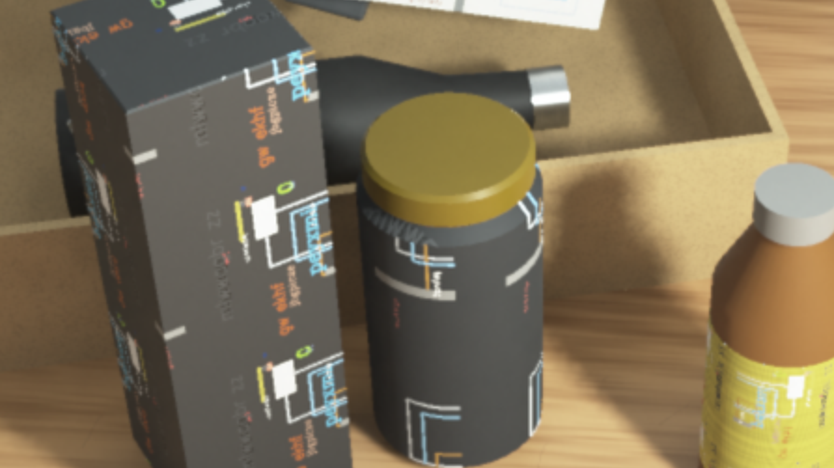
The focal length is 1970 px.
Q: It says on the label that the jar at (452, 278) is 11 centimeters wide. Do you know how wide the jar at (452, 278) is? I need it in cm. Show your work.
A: True size ~ 11.0 cm (given)
Answer: 11.0 cm
